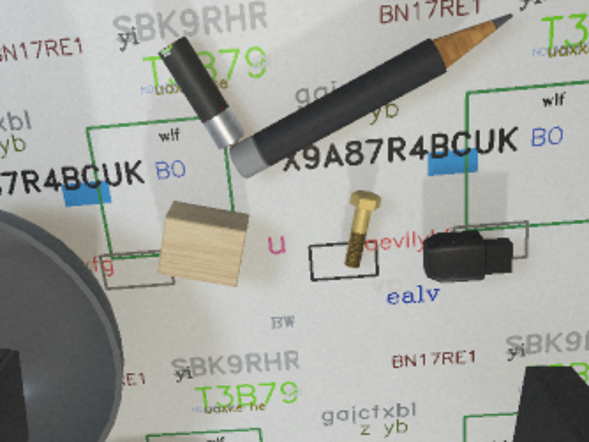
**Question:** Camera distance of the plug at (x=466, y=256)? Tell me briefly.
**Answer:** Looks like 29 cm.

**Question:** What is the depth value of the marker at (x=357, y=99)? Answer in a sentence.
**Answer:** It's 26.4 cm away.

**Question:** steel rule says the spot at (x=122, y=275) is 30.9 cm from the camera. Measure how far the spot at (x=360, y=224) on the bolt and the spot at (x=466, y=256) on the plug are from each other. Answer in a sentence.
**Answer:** It comes to 5.1 cm.

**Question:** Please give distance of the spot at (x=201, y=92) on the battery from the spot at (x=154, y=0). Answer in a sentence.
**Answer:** I get 4.5 cm.

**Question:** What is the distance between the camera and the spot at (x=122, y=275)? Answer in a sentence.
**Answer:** The camera is 30.9 cm from the spot at (x=122, y=275).

